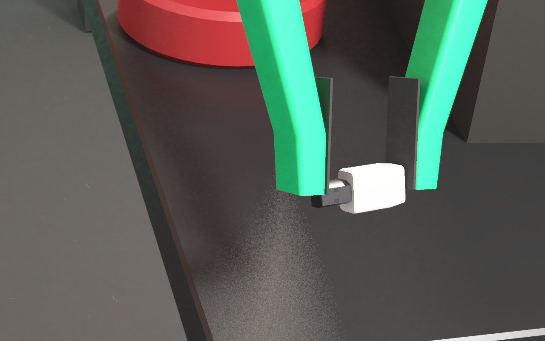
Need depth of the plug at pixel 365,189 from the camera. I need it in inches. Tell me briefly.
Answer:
About 15 inches.
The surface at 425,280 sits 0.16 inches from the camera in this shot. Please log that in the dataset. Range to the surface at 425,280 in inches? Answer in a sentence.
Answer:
It looks closer to 19.1 inches, so I'd double-check that 0.16 inches.
